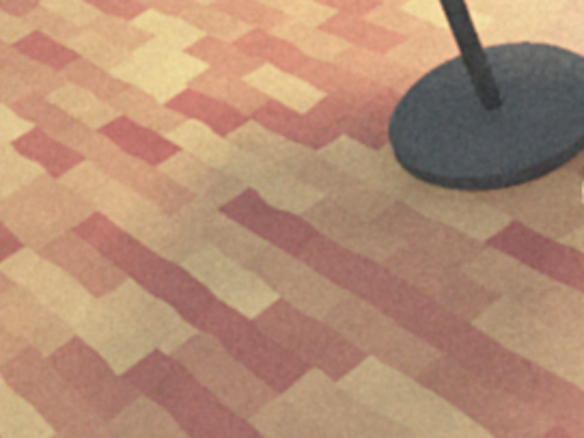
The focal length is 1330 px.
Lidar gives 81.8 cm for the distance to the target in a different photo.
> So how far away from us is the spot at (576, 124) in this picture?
65.7 cm
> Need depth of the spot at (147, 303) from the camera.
67.9 cm
